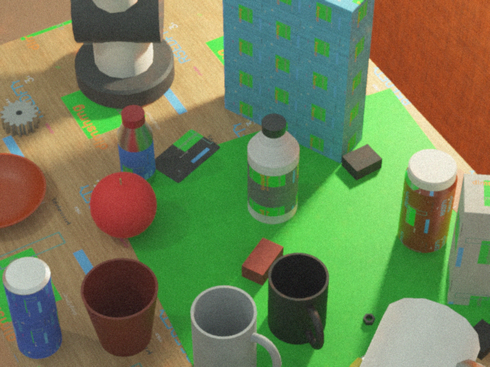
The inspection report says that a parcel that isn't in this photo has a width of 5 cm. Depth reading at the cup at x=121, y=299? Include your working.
Real size ≈ 8.3 cm
Endpoints: (90, 320), (158, 291)
Size in pixels = √((158 − 90)² + (320 − 291)²) = 74 px
Focal length ≈ 1310 px
Distance from the camera = focal length × real size / size in pixels = 1310 × 8.3 / 74 = 146.9 cm
